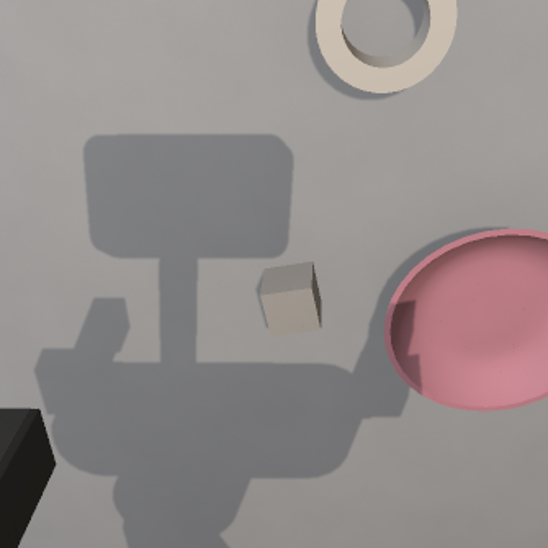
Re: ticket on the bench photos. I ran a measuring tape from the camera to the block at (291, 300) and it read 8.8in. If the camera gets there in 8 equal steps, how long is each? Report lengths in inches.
1.1in
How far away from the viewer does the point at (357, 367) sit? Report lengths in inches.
10.3in
